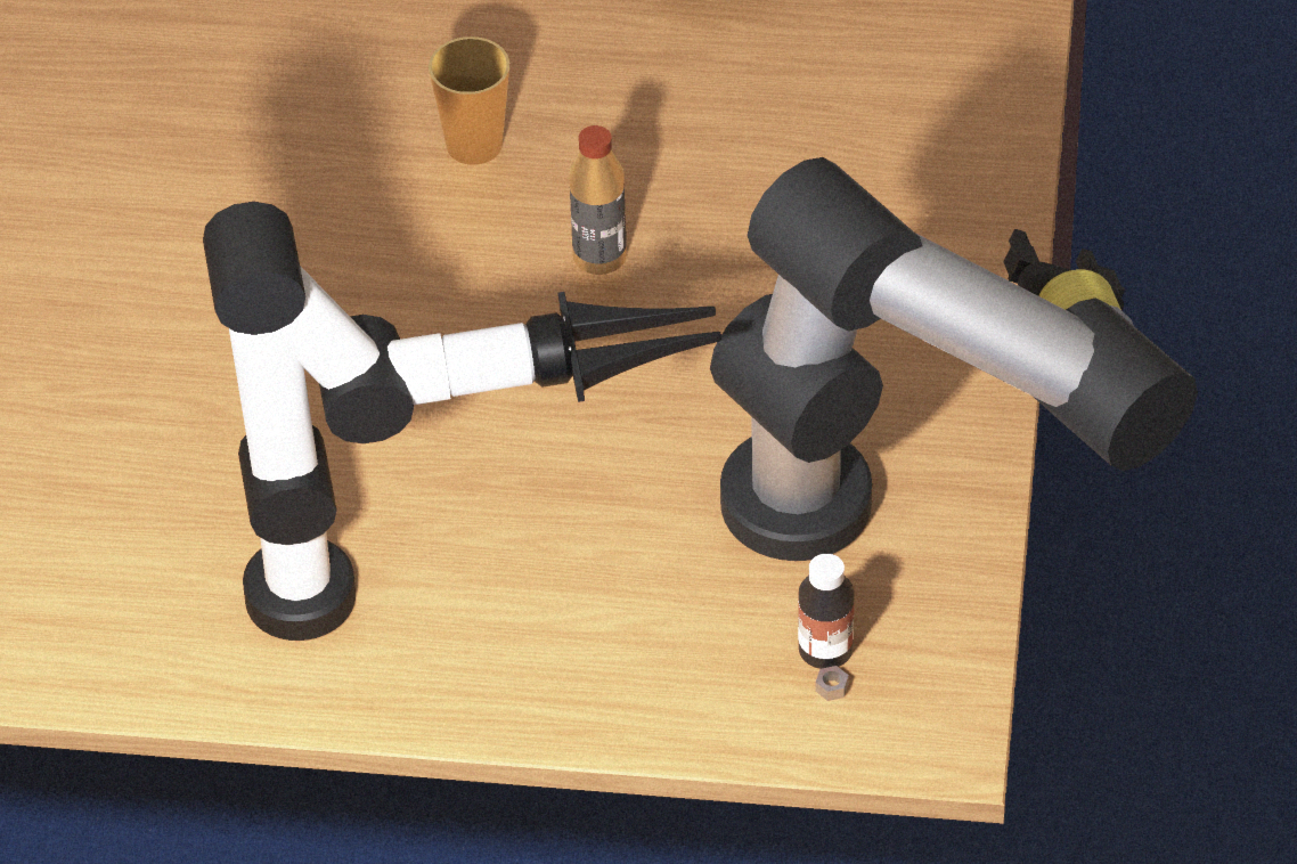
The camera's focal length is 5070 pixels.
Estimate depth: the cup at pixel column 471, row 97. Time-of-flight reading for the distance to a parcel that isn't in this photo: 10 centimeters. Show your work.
True size ≈ 12.0 cm
Edge pixels: (468, 37), (468, 163)
Apparent size = 163 - 37 = 126 px
Distance from the camera = focal length × true size / apparent size = 5070 × 12.0 / 126 = 482.9 cm
